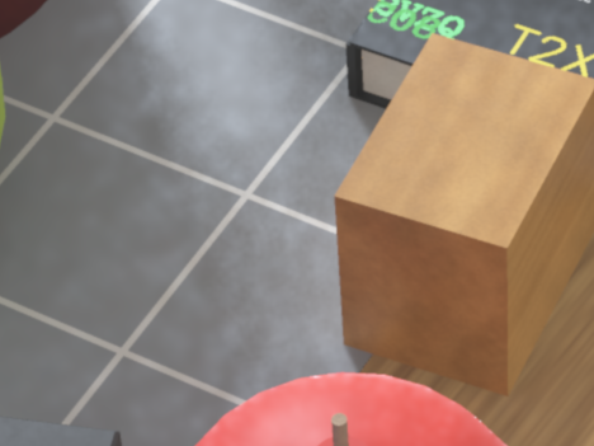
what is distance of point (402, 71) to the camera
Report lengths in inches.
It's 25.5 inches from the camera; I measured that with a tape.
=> 25.5
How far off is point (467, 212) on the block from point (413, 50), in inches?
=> 2.9
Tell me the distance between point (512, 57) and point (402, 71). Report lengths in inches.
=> 1.9
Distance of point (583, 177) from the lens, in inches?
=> 24
